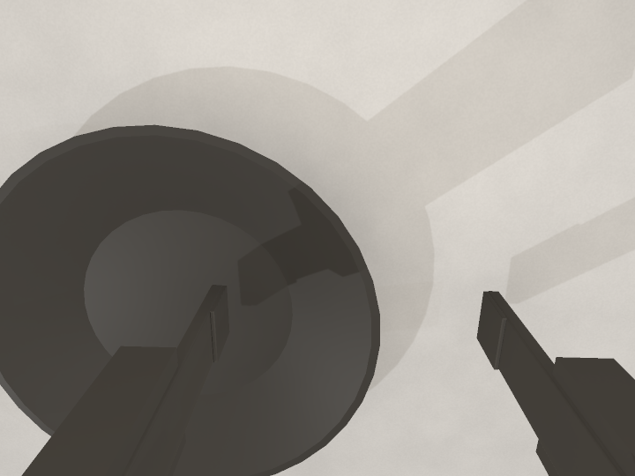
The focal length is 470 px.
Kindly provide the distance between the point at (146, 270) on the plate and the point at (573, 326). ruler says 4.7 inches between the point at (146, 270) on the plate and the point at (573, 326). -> 4.7 inches
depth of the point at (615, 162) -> Approximately 4.5 inches
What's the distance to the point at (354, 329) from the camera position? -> Approximately 4.7 inches
